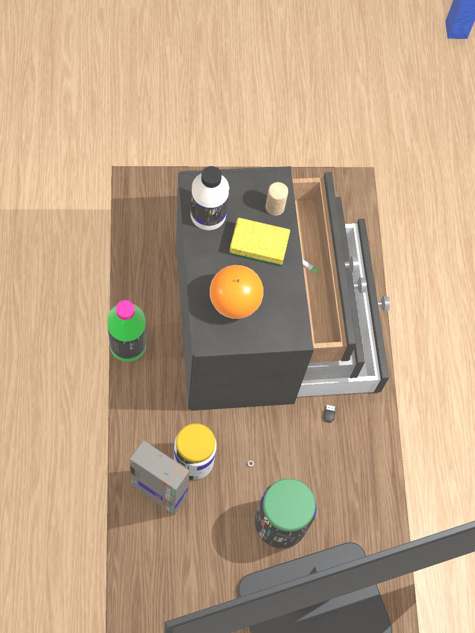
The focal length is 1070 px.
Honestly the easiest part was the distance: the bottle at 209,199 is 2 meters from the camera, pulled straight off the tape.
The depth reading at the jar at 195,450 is 2.11 meters.
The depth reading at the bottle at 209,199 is 2 meters.
